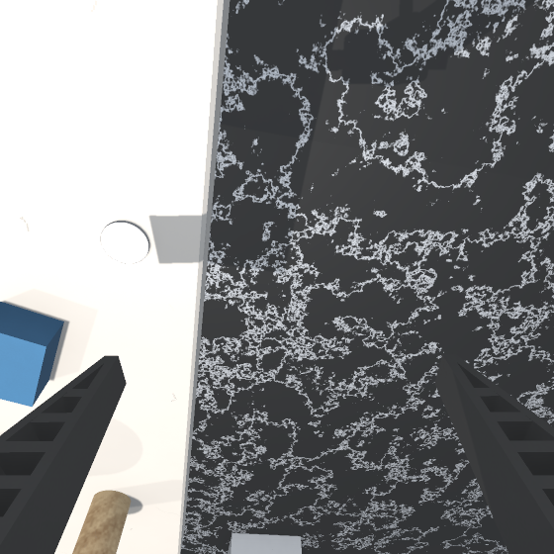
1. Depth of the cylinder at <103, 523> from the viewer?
That's 27.7 cm.
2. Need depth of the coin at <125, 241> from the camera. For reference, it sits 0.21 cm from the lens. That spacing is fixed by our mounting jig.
About 17.7 cm, going by the photo. Is 0.21 cm a typo?
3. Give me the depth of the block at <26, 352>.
Maybe 18.9 cm.
